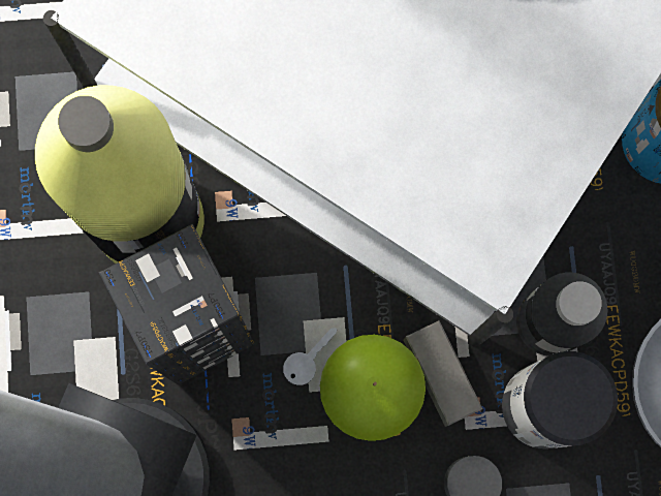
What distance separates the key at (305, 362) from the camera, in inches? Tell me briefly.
I'd say 42.2 inches.
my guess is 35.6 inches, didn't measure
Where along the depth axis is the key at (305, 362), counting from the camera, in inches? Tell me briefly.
The camera is 42.2 inches from the key at (305, 362).
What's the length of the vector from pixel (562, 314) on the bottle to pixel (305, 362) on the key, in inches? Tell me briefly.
I get 8.6 inches.
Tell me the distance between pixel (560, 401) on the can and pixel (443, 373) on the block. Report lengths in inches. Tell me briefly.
Just about 4.7 inches.
